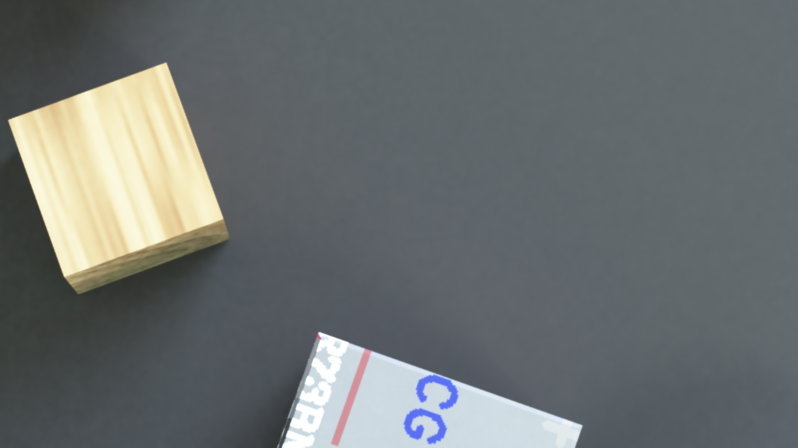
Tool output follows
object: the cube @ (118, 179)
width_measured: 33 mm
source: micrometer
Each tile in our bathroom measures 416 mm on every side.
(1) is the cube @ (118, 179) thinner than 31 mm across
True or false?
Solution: False
